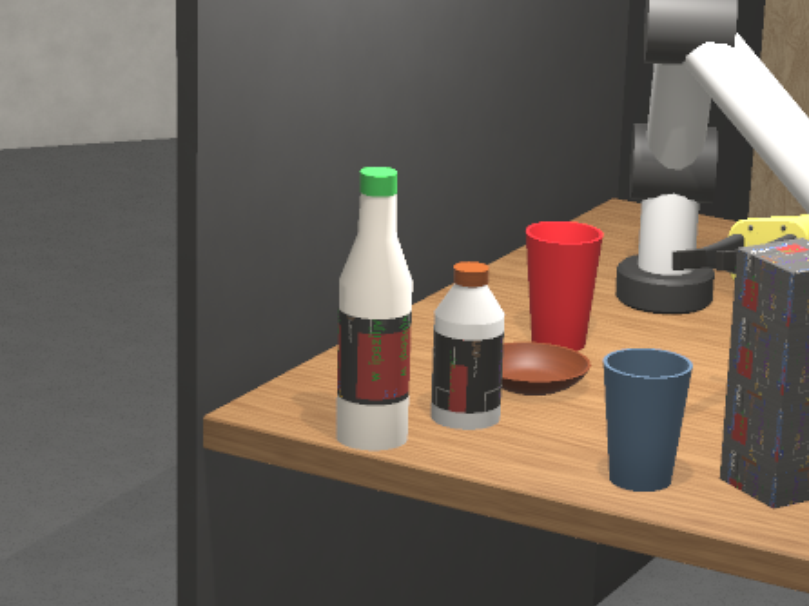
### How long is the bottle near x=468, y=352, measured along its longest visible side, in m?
I'd put the bottle near x=468, y=352 at 0.14 metres.

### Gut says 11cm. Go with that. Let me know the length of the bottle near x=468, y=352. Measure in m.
close to 0.14 metres

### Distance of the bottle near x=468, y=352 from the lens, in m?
Close to 2.33 metres.

